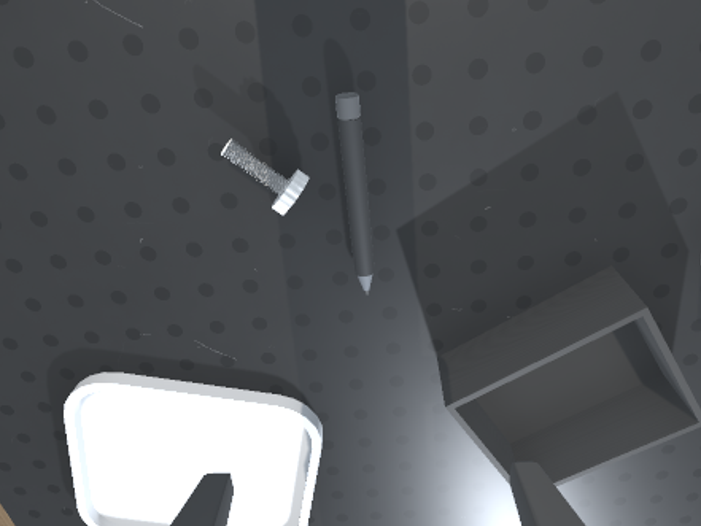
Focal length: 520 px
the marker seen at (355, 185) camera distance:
13 inches.
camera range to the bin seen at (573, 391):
16 inches.
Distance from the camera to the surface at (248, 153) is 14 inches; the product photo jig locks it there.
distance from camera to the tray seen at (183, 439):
19 inches.
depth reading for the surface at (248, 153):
14 inches.
